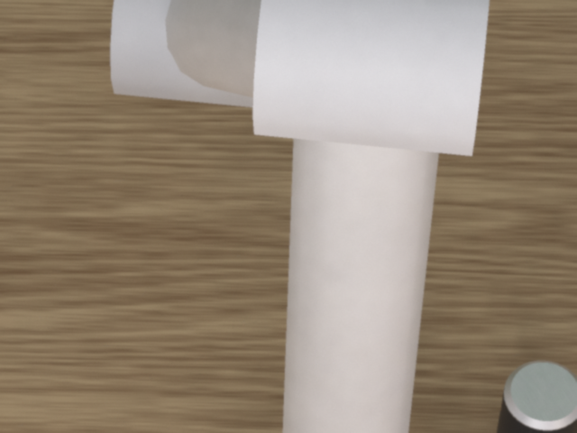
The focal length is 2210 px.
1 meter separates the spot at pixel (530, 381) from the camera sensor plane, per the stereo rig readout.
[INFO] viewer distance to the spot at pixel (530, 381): 1 meter.
